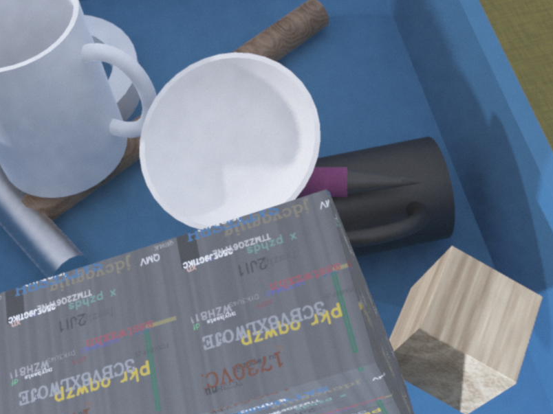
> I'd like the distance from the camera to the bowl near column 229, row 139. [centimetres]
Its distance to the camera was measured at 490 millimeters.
49
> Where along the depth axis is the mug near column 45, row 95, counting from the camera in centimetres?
48
